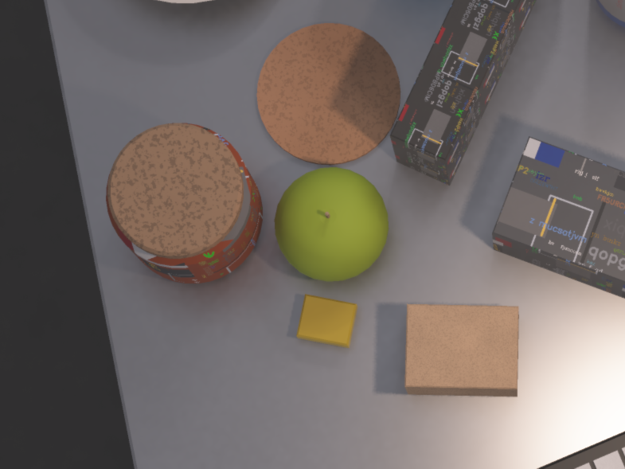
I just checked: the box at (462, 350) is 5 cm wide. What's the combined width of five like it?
25 cm
